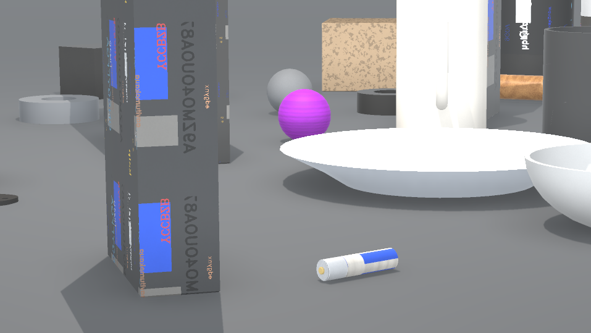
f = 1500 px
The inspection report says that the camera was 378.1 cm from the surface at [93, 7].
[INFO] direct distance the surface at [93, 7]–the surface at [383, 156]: 275 cm
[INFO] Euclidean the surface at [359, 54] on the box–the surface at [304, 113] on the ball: 44.4 cm
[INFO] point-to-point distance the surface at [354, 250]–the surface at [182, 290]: 13.4 cm
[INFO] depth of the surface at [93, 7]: 378.1 cm
